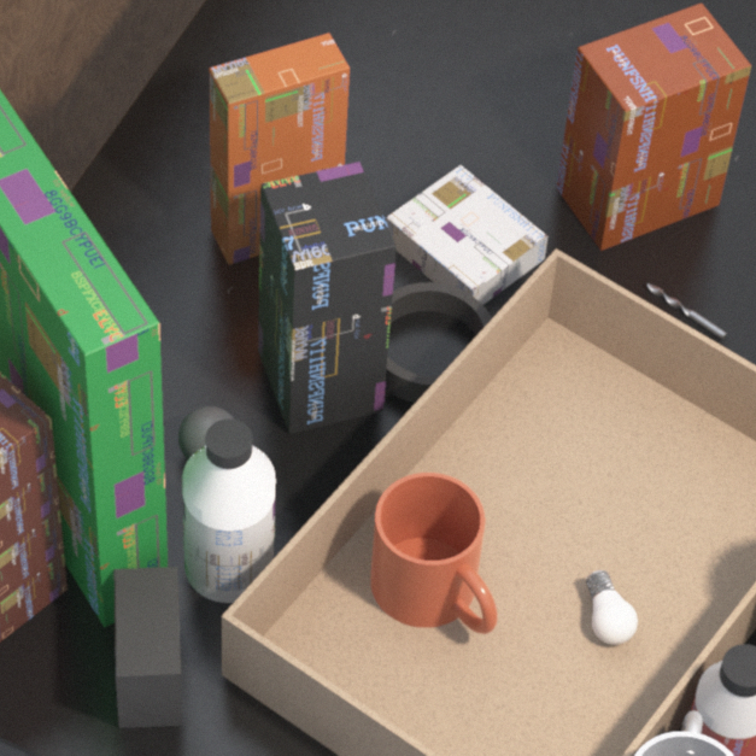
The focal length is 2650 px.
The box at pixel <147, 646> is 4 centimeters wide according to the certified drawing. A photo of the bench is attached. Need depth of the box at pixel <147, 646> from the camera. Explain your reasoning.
Real size = 4.0 cm (given)
Edges: (116, 648), (179, 646)
Apparent size = sqrt((179 - 116)**2 + (648 - 646)**2) = 63 px
Depth = focal length * real size / apparent size = 2650 * 4.0 / 63 = 168.3 cm
